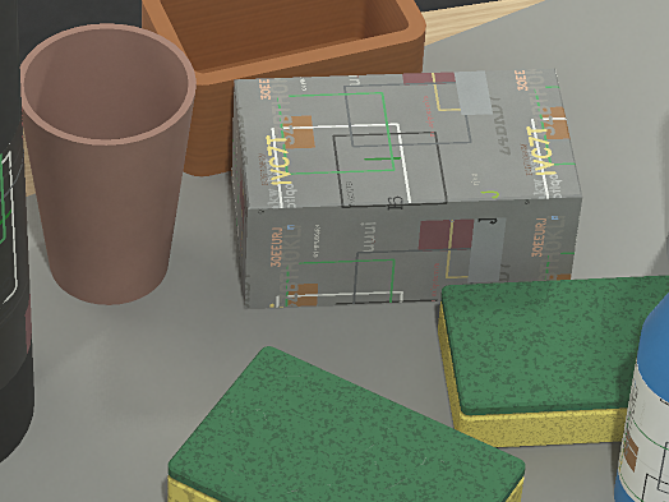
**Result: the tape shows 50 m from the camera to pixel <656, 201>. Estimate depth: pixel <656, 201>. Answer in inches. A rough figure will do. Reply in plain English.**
It looks closer to 50 inches, so I'd double-check that 50 m.

